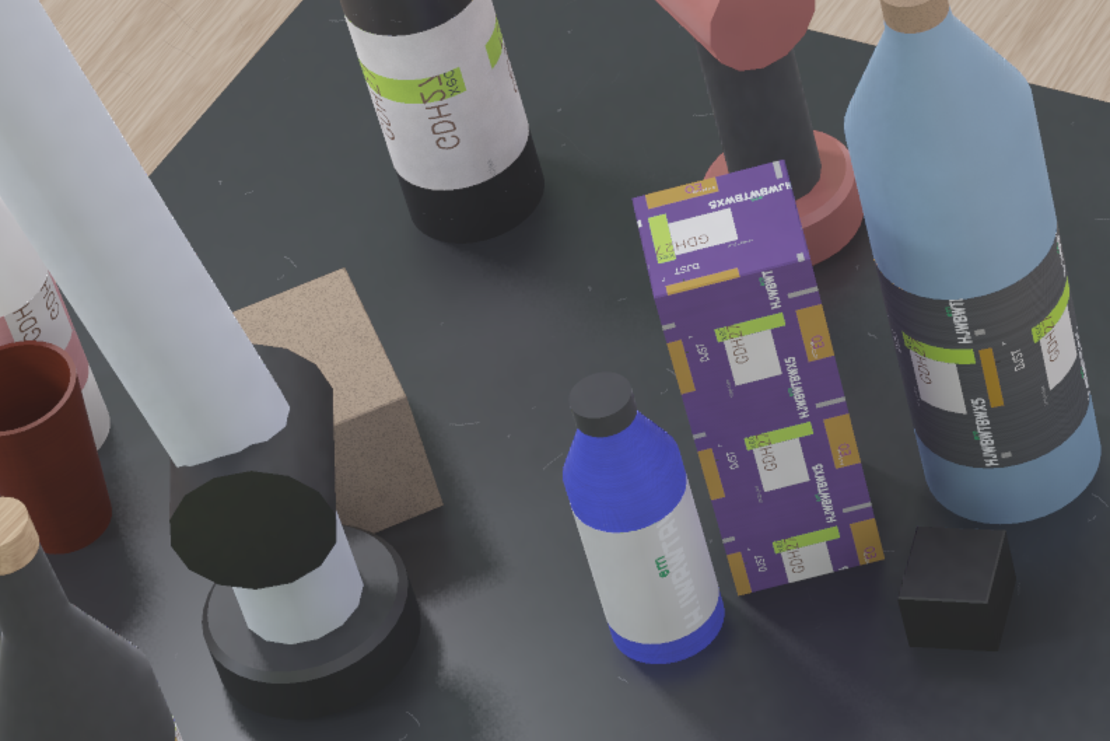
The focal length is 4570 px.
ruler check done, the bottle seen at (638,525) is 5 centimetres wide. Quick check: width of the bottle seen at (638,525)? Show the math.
True span ≈ 5.0 cm (given)
Answer: 5.0 cm
